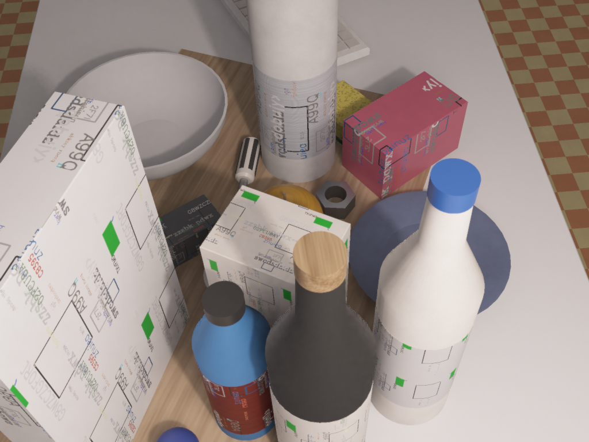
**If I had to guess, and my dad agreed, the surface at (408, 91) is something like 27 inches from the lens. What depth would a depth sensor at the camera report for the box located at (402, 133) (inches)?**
29 inches or so.

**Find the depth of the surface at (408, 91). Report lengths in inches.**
Its depth is about 31 inches.

